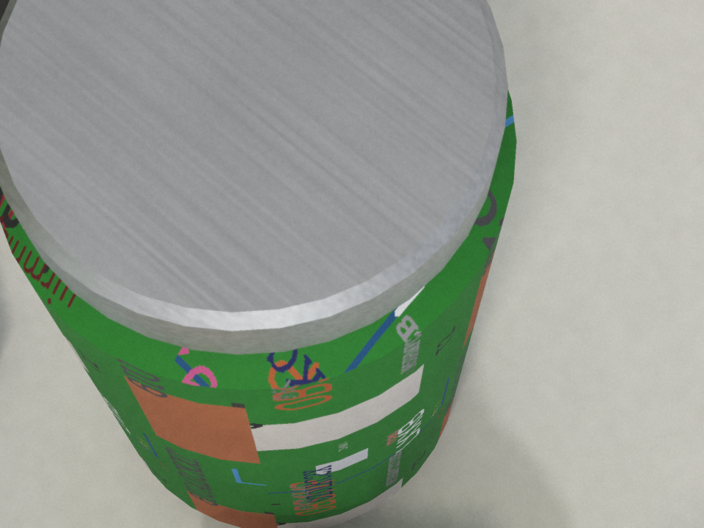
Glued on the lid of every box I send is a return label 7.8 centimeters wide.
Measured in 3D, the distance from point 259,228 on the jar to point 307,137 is 1.6 centimeters.
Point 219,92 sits 19.6 centimeters from the camera.
